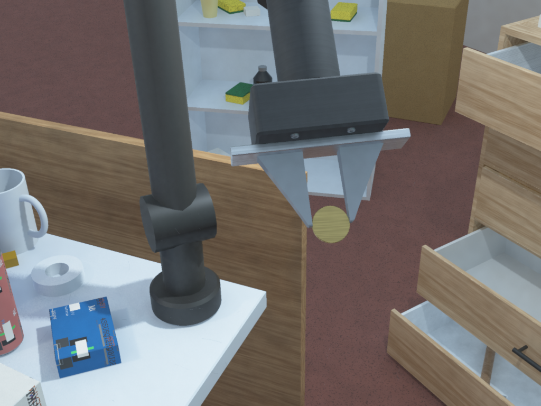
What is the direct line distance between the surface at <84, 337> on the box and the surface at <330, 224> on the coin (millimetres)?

490 millimetres

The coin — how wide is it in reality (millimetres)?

22 millimetres

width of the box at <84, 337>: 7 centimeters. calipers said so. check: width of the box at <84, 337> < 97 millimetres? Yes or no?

yes

